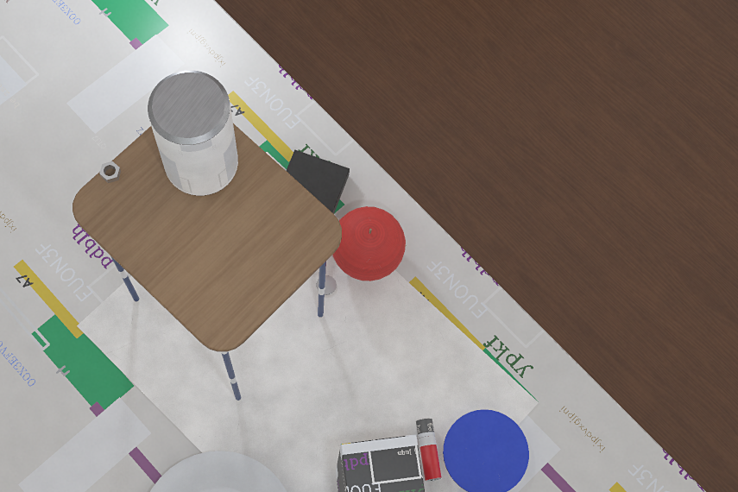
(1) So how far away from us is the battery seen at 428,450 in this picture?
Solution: 123.5 centimetres
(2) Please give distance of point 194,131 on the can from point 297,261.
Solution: 16.2 centimetres
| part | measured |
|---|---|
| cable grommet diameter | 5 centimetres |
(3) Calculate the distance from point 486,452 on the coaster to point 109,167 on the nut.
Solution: 52.1 centimetres
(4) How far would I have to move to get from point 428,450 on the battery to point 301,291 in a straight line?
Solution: 23 centimetres
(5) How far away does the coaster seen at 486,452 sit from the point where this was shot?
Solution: 125.1 centimetres
